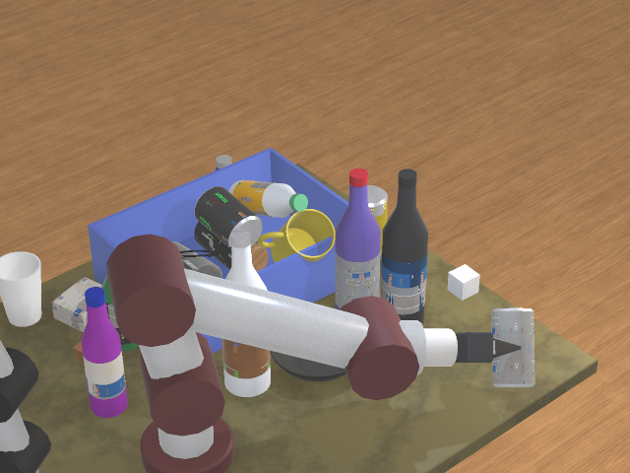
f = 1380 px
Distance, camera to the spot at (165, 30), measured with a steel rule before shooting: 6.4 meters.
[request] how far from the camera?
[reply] The camera is 6.4 meters from the spot at (165, 30).
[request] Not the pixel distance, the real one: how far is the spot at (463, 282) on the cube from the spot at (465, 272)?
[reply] 0.04 meters
